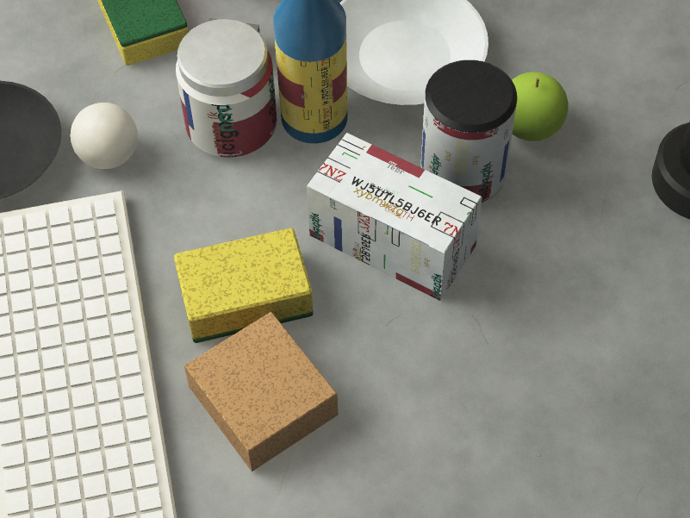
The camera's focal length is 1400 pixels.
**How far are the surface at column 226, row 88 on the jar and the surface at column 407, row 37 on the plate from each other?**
22.2 centimeters.

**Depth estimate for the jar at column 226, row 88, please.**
113.7 centimeters.

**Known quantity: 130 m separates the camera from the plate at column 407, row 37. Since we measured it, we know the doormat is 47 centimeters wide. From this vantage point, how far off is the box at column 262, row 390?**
105.4 centimeters.

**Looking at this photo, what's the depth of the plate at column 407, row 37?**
It looks closer to 128.4 centimeters, so I'd double-check that 130 m.

